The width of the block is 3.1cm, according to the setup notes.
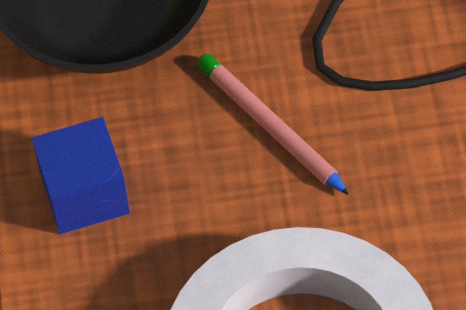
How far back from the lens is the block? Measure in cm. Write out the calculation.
Physical size = 3.1 cm, as given
Opposite edges: (44, 186), (119, 163)
Apparent size = sqrt((119 - 44)**2 + (186 - 163)**2) = 78 px
Focal length ~ 2010 px
Distance = focal length * physical size / apparent size = 2010 * 3.1 / 78 = 79.9 cm
